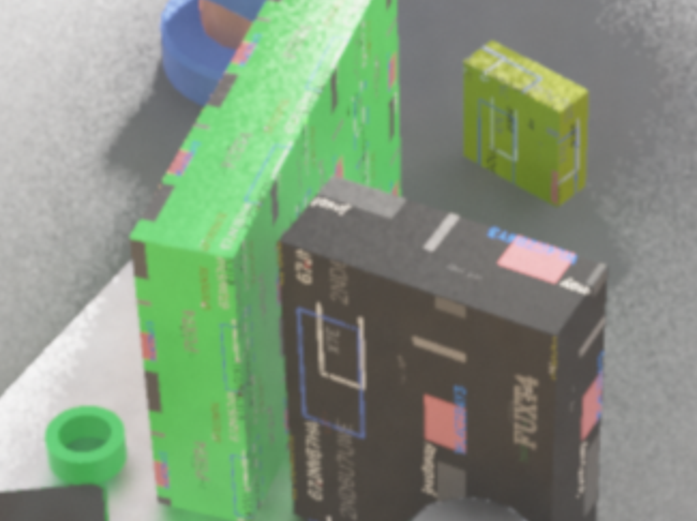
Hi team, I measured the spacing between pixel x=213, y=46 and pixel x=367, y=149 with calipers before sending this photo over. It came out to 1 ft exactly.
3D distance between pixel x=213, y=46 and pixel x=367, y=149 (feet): 1
